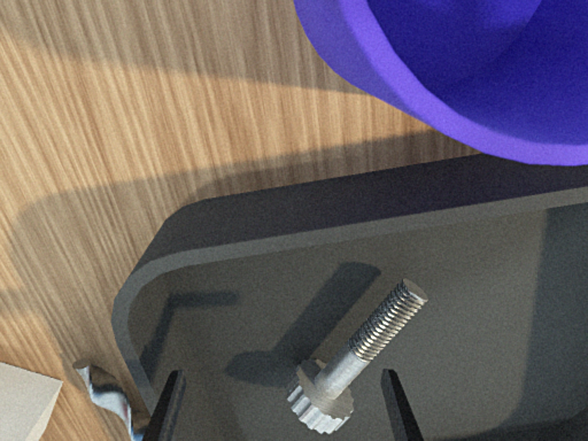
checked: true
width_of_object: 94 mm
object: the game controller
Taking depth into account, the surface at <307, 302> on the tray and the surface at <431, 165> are 73 mm apart.
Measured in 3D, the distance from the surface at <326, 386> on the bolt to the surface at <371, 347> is 26 mm.
